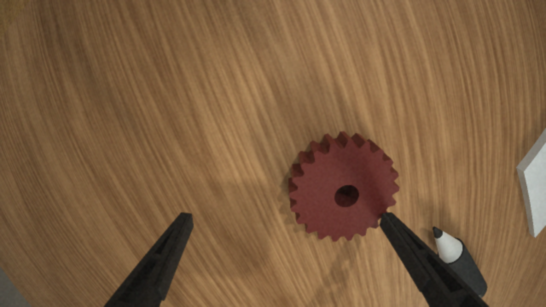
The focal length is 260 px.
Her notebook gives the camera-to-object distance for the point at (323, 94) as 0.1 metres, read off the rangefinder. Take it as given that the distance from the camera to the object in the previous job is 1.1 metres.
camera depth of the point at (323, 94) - 0.1 metres.
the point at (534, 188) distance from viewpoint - 0.1 metres.
